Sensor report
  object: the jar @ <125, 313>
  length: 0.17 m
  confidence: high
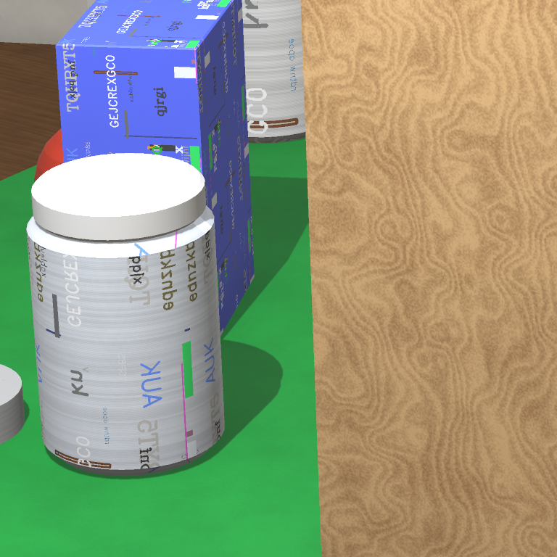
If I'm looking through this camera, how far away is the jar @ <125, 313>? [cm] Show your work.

Actual size = 17.0 cm (your figure)
Edges: (115, 154), (137, 475)
Size in the image = sqrt((137 - 115)^2 + (475 - 154)^2) = 322 px
Focal length: about 3020 px
Distance from the camera = focal length * actual size / size in the image = 3020 * 17.0 / 322 = 159.4 cm
